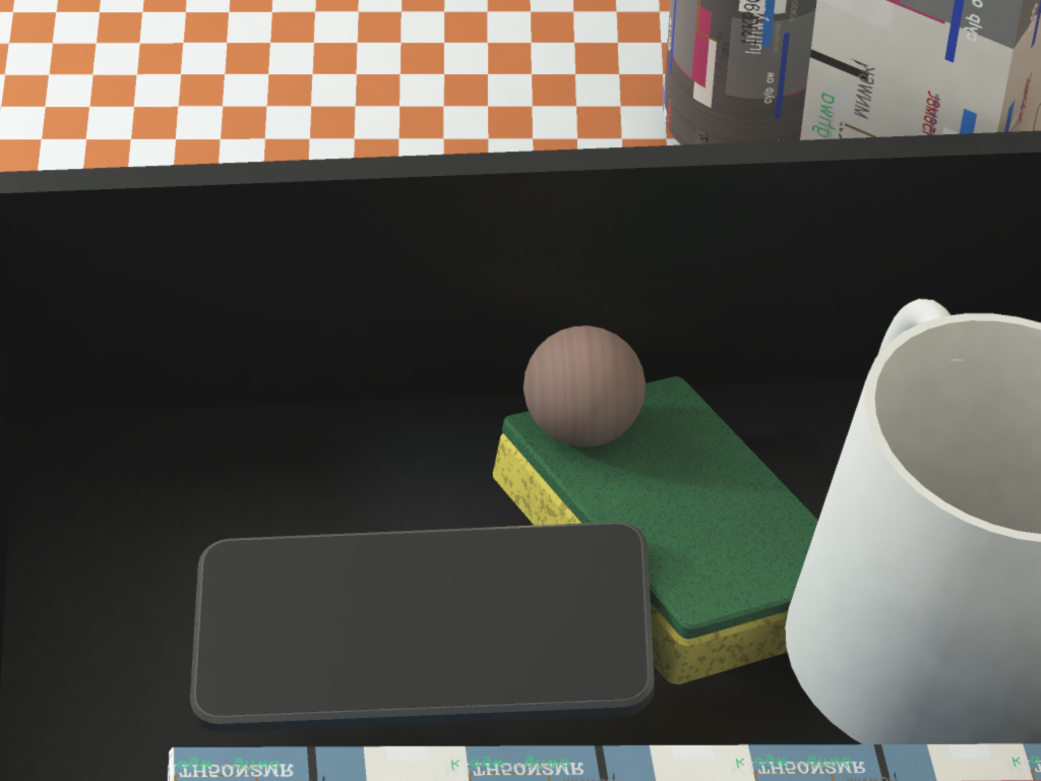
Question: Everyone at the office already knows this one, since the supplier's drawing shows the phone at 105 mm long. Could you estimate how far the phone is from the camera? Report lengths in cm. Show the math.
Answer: True size = 10.5 cm (your figure)
Edges: (194, 637), (649, 617)
Apparent size = √((649 − 194)² + (637 − 617)²) = 455 px
Focal length ≈ 3060 px
Distance = focal length × true size ÷ apparent size = 3060 × 10.5 ÷ 455 = 70.6 cm
